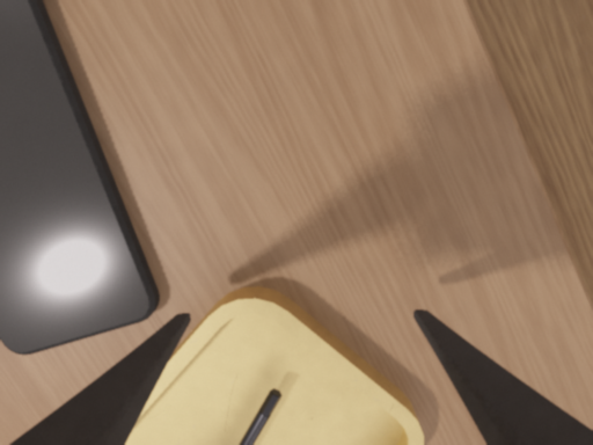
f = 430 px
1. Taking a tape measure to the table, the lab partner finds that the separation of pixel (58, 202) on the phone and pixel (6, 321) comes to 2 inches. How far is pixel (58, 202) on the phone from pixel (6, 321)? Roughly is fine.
2 inches
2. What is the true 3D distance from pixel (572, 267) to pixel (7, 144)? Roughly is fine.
8 inches
